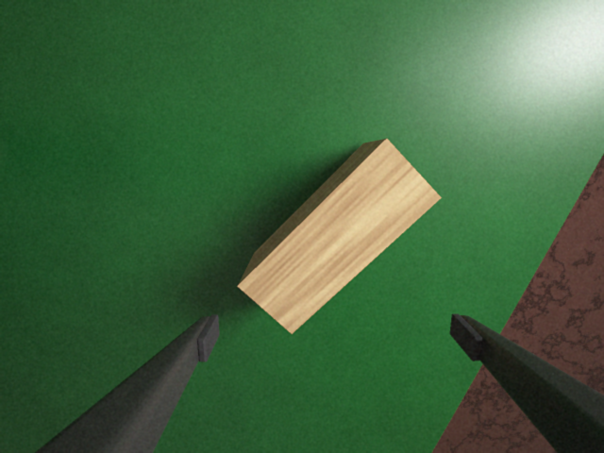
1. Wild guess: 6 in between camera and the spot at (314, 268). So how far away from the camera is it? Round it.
About 7 in.
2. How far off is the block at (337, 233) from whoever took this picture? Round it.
It's about 7 in away.
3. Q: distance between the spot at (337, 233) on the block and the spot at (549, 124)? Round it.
Somewhere around 7 in.
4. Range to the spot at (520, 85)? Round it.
I'd estimate 8 in.
